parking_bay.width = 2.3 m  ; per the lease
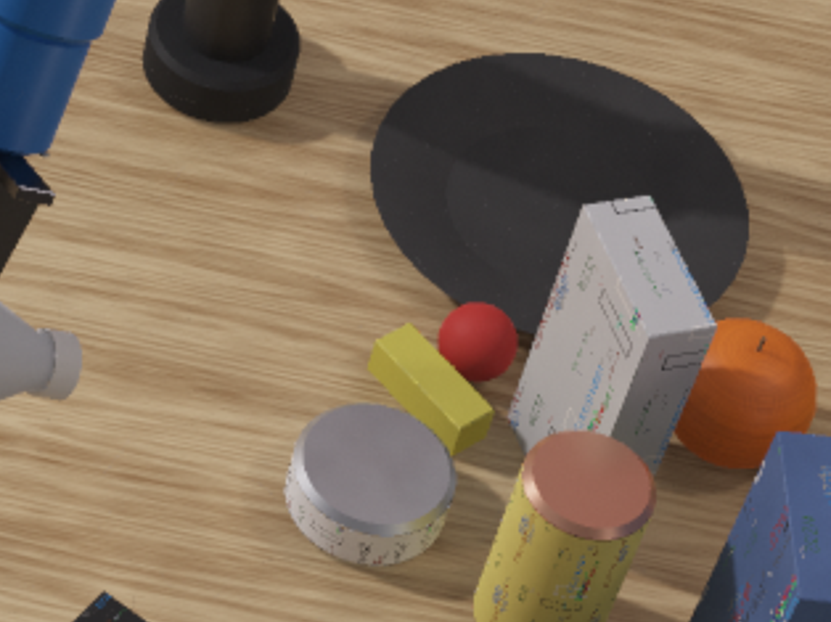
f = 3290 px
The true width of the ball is 0.04 m.
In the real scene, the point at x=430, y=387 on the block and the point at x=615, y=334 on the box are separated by 0.15 m, point to point.
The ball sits 1.75 m from the camera.
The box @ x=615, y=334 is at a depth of 1.62 m.
